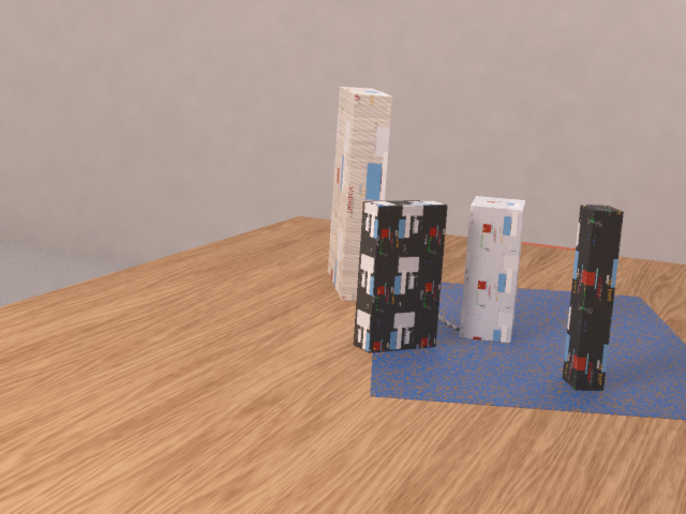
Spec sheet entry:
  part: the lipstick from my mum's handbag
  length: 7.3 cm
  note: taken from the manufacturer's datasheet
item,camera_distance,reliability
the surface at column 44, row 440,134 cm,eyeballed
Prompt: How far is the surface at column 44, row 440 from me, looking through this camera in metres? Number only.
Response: 1.022

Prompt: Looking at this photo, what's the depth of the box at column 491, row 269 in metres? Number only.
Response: 1.447

